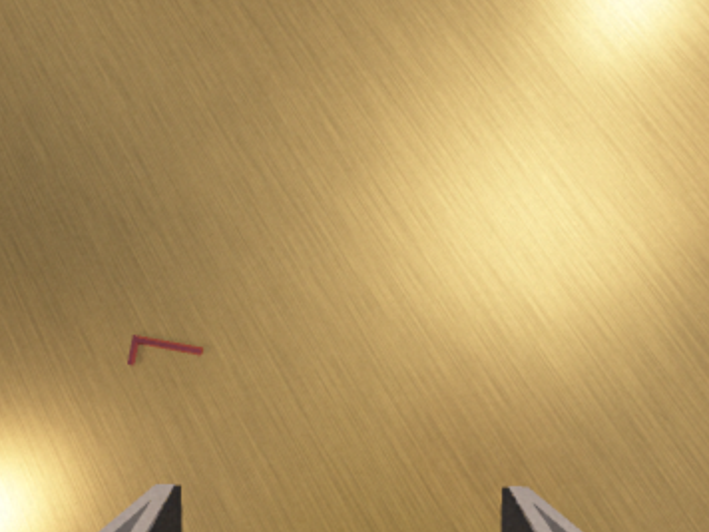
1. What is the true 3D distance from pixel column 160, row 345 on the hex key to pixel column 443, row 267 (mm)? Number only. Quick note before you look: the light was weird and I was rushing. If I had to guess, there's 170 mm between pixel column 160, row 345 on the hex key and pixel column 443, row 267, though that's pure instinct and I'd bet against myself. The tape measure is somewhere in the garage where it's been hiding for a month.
189
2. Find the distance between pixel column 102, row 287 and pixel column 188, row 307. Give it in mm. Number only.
65
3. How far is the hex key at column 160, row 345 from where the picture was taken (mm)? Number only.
422
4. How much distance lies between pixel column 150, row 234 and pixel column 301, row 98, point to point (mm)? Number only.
138
